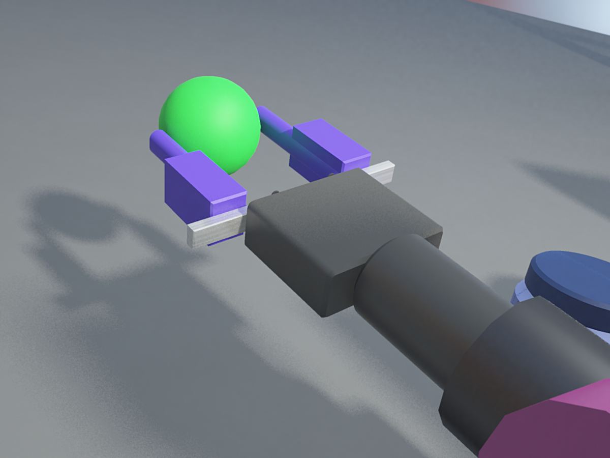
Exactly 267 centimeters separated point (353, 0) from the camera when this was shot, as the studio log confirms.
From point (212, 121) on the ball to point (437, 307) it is 15 centimeters.
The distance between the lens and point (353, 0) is 267 centimeters.
